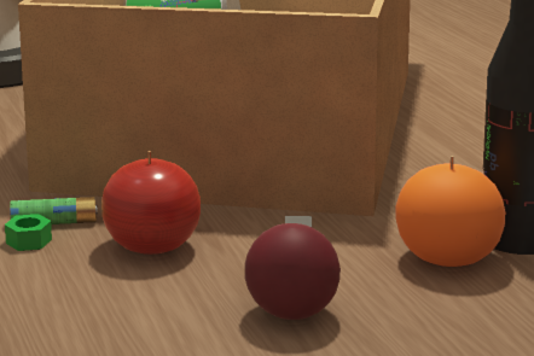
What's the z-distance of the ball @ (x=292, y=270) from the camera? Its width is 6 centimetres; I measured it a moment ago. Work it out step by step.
True size = 6.0 cm, as given
Edges: (258, 237), (326, 304)
Apparent size = √((326 − 258)² + (304 − 237)²) = 95 px
Focal length ≈ 1340 px
Distance from the camera = focal length × true size / apparent size = 1340 × 6.0 / 95 = 84.6 cm
